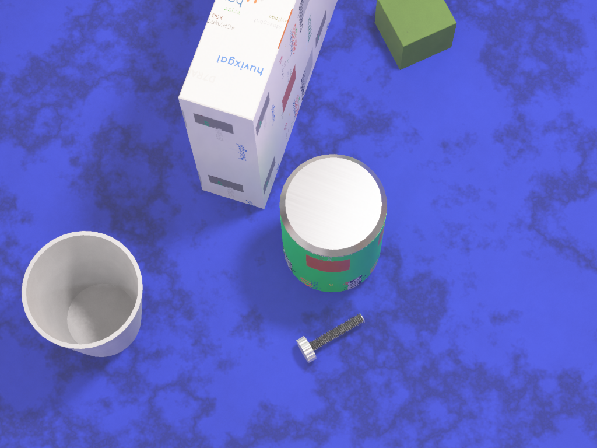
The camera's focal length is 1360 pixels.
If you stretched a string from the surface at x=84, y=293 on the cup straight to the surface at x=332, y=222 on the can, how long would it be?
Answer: 21.5 cm
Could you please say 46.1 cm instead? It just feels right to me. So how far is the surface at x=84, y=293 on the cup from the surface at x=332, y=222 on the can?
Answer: 21.5 cm
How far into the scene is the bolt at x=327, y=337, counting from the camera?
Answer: 100.4 cm
